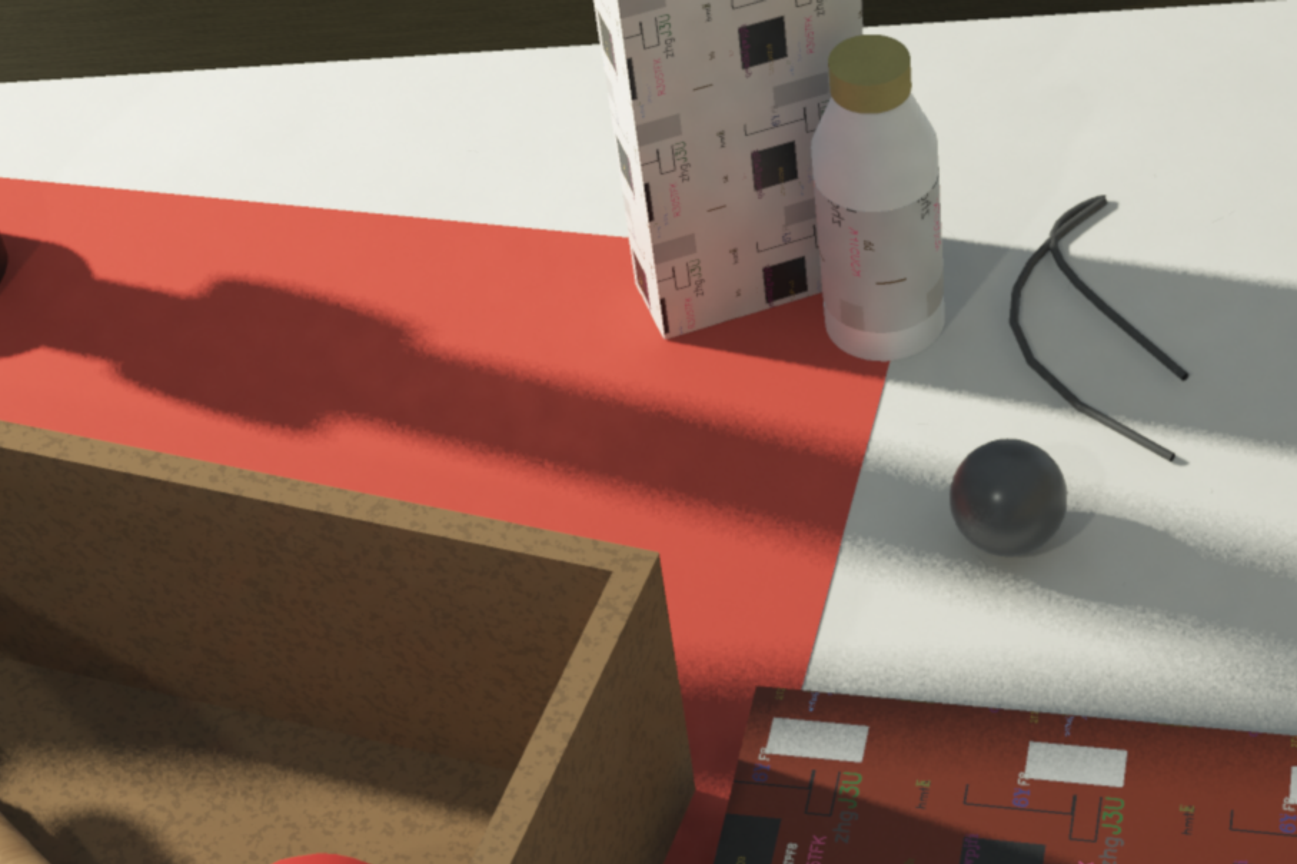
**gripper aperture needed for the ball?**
4.2 cm

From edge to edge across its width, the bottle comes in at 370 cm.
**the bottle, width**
That 370 cm doesn't fit this picture. I'd estimate 4.6 cm.

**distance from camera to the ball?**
99 cm

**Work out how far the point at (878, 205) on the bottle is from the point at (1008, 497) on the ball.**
12.5 cm

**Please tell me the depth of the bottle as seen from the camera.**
103.4 cm

